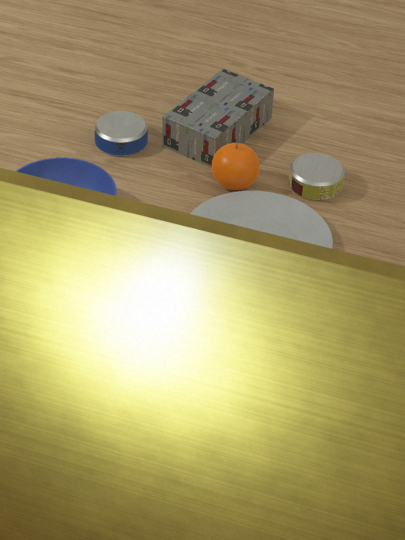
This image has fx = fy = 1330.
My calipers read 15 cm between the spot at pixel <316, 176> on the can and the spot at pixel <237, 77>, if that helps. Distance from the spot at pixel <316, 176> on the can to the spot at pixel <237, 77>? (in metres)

I get 0.15 metres.

